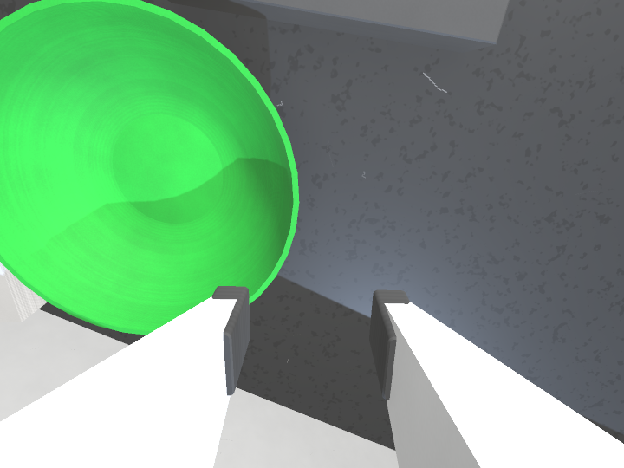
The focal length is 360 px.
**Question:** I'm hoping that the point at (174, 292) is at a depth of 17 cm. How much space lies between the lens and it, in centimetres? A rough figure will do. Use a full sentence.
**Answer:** The point at (174, 292) is at a depth of 23 cm.

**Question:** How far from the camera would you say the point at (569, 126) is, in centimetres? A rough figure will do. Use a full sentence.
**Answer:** The point at (569, 126) sits 22 cm from the camera.

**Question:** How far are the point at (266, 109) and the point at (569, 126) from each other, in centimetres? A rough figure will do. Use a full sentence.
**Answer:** The direct distance between the point at (266, 109) and the point at (569, 126) works out to 19 cm.

